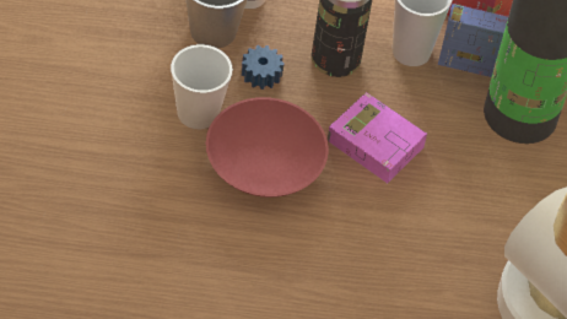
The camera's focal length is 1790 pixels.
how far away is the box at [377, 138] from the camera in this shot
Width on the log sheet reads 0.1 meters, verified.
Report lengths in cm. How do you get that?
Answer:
Real span = 10.0 cm (your figure)
Edges: (344, 114), (409, 160)
Span in pixels = sqrt((409 - 344)**2 + (160 - 114)**2) = 80 px
Depth = focal length * real span / span in pixels = 1790 * 10.0 / 80 = 223.8 cm
